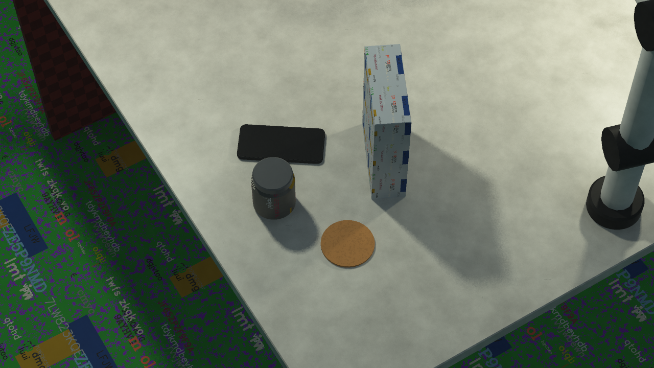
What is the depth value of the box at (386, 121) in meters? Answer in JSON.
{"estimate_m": 2.29}

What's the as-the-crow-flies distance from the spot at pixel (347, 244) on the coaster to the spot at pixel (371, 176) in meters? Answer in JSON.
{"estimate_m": 0.13}

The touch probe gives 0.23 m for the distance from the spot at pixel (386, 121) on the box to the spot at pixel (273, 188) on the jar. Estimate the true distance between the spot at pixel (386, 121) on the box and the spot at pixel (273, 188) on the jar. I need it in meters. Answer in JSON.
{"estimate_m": 0.23}

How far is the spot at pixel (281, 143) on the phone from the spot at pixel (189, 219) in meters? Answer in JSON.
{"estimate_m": 0.22}

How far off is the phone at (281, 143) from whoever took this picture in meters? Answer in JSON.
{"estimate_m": 2.5}

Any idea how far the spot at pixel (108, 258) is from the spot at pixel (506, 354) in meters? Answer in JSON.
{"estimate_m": 0.94}

